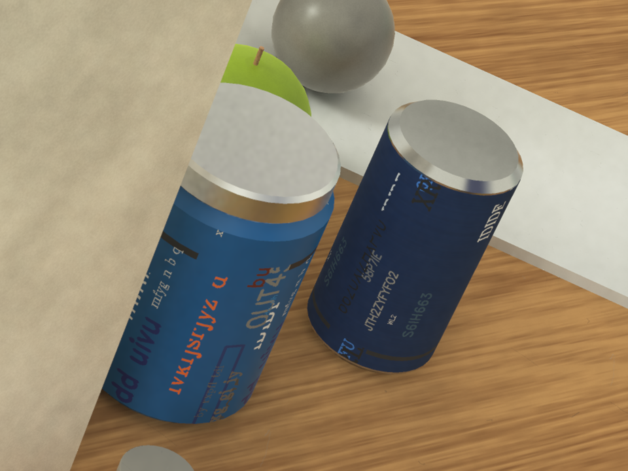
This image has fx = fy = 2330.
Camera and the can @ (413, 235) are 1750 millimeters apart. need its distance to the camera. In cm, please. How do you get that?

Depth ≈ 175.0 cm (given)
No estimate is needed, so the answer is 175.0 cm.
